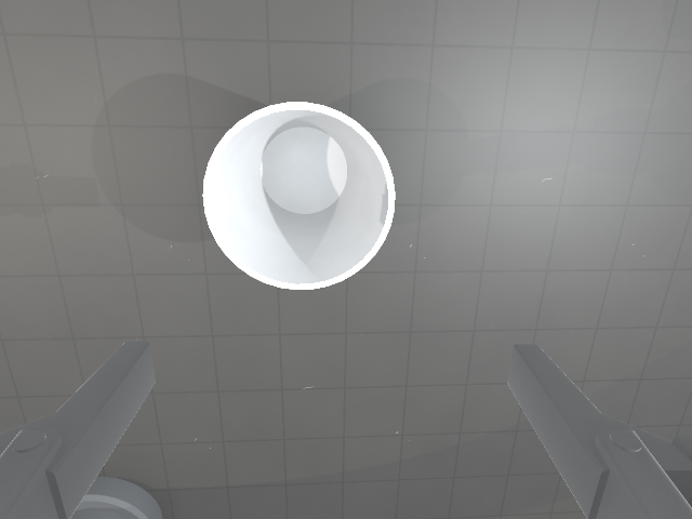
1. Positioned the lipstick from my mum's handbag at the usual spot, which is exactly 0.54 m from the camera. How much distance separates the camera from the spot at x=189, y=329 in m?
0.315 metres or so.
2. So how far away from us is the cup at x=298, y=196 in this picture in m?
Around 0.282 metres.
